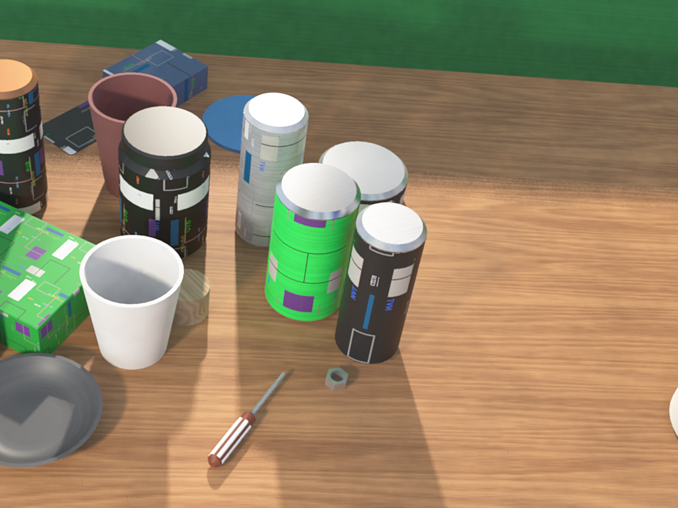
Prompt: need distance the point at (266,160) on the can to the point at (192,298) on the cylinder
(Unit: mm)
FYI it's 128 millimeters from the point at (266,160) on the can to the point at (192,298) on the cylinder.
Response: 128 millimeters

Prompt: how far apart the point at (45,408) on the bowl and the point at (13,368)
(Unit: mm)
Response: 40 millimeters

